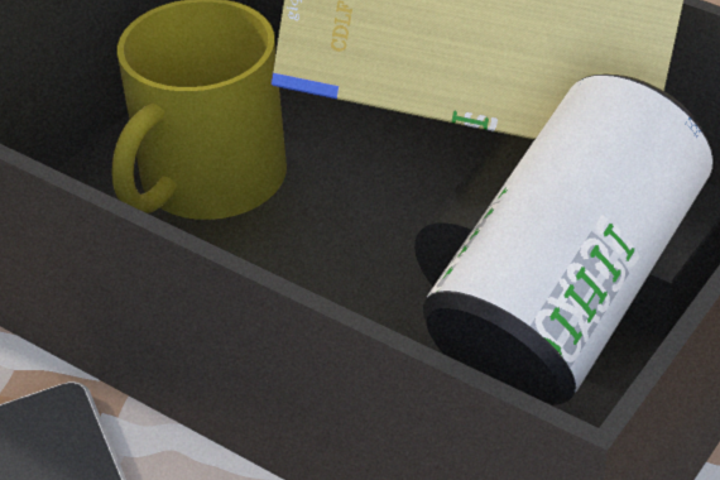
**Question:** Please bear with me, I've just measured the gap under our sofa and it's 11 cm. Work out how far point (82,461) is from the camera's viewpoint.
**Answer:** approximately 67.4 cm

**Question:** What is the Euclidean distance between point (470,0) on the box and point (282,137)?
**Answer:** approximately 17.8 cm

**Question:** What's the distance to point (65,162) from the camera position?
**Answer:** approximately 82.9 cm

